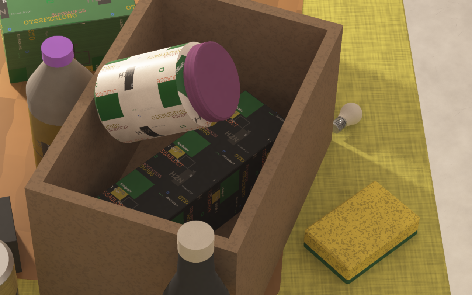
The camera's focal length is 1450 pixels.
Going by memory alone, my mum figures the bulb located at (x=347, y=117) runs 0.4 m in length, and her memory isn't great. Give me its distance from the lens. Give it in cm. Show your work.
Physical size ≈ 3.4 cm
Edge pixels: (333, 123), (360, 108)
Size in pixels = √((360 − 333)² + (123 − 108)²) = 31 px
Distance from the camera = focal length × physical size ÷ size in pixels = 1450 × 3.4 ÷ 31 = 159.0 cm
